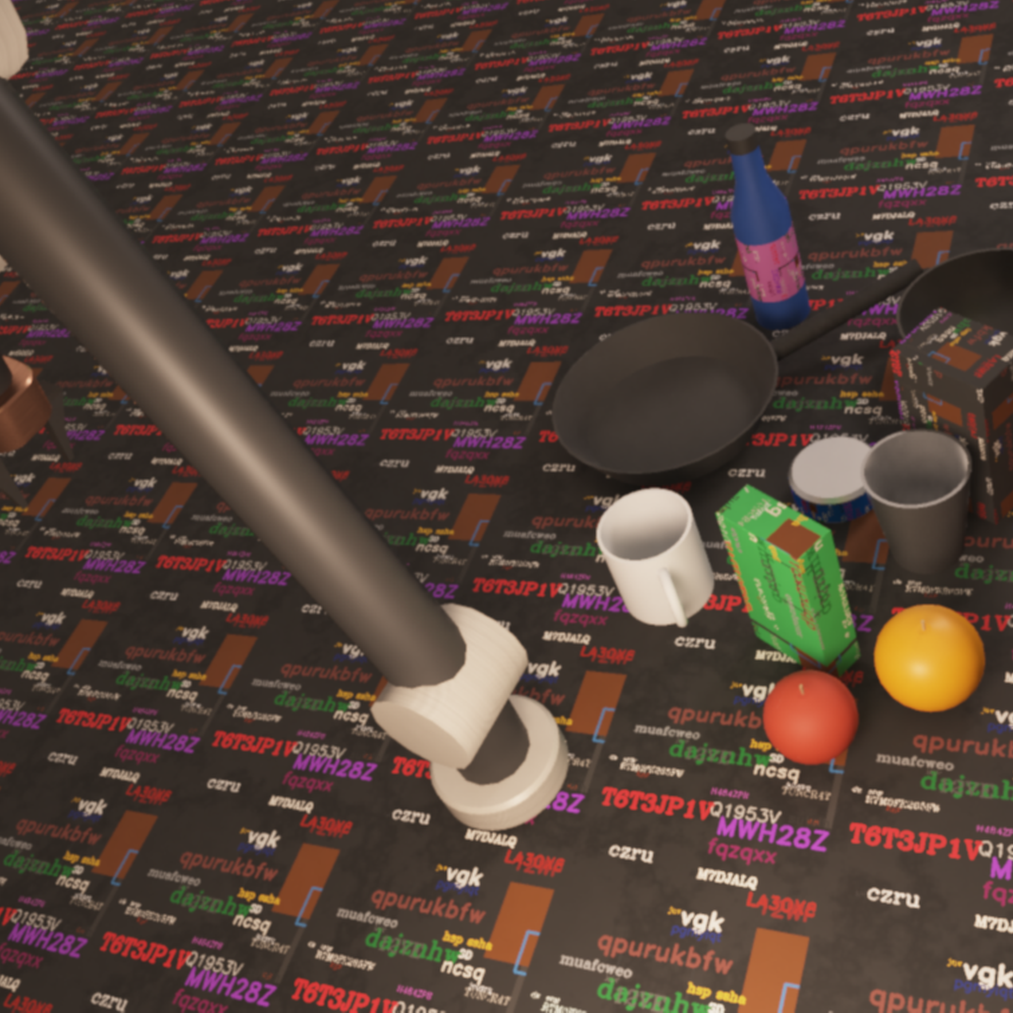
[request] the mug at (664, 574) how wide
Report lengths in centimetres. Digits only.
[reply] 8.3
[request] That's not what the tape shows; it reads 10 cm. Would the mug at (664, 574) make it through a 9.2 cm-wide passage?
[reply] no
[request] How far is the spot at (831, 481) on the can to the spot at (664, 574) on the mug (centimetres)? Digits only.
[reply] 23.3
